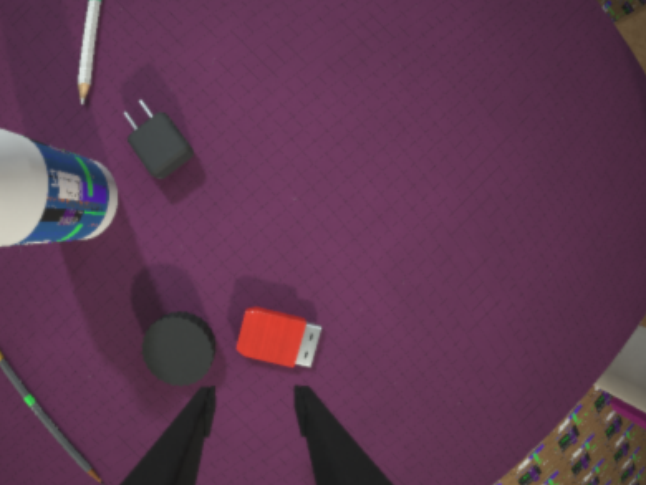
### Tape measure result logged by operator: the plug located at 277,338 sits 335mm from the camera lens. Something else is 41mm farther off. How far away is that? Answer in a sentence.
Going by the figure you gave, it's 376mm.

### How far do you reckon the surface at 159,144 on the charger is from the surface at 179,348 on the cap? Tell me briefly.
177mm

